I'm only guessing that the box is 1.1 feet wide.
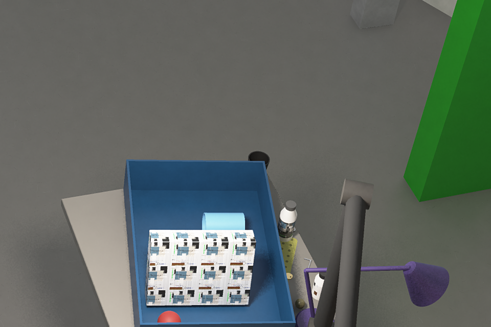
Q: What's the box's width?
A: 0.9 feet
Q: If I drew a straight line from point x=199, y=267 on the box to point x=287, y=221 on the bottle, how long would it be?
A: 1.2 feet
